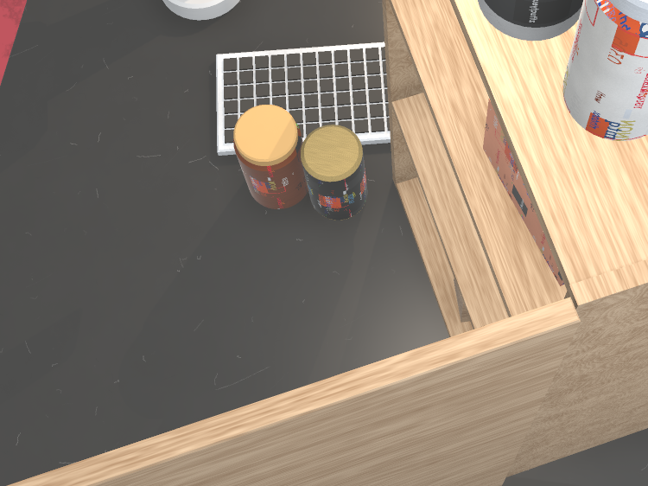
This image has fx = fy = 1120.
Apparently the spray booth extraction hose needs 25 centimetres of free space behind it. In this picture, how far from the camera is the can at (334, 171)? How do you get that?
True span ≈ 6.2 cm
Opposite edges: (305, 176), (364, 168)
Span in the image = sqrt((364 - 305)^2 + (176 - 168)^2) = 60 px
Distance from the camera = focal length * true span / span in the image = 1120 * 6.2 / 60 = 115.7 cm
